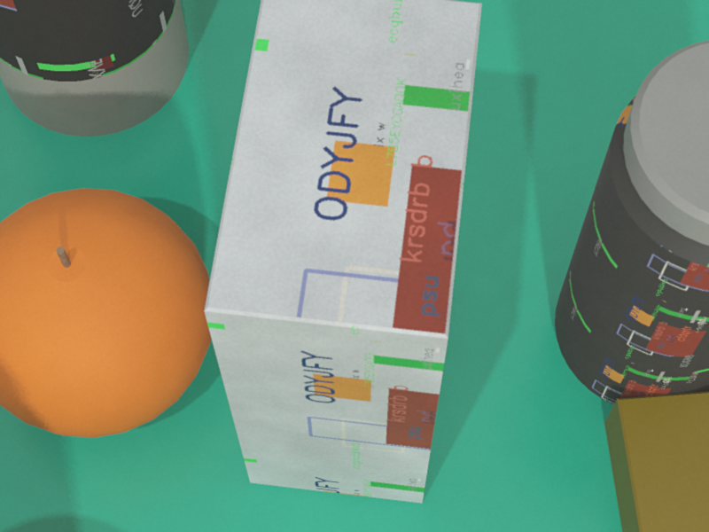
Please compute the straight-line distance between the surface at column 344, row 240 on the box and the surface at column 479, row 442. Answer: 16.3 cm
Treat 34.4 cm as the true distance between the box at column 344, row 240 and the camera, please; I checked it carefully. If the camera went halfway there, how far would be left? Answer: 17.2 cm
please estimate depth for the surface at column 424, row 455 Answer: 42.3 cm
